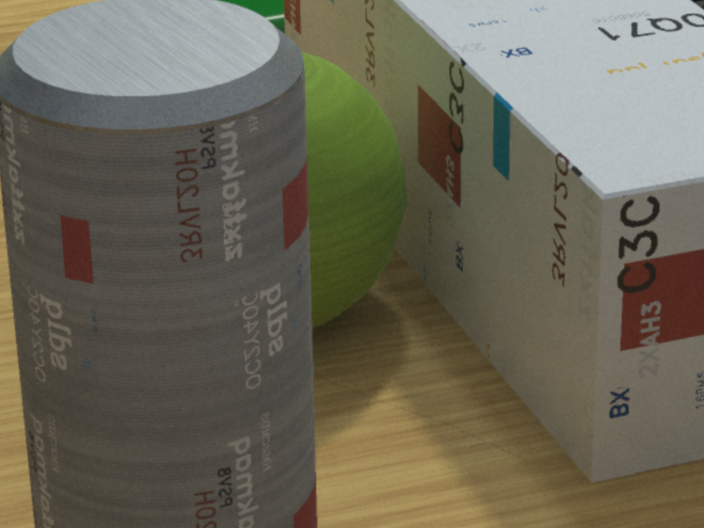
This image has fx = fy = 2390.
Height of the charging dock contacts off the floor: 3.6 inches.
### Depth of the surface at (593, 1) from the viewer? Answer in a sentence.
I'd say 23.3 inches.

